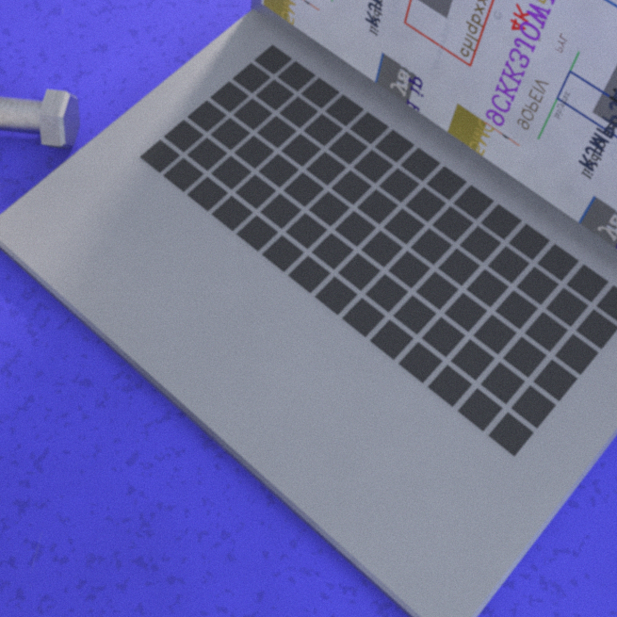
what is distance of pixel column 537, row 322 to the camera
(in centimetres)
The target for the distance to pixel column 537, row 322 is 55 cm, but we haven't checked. 48 cm
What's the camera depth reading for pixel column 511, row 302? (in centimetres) 48 cm
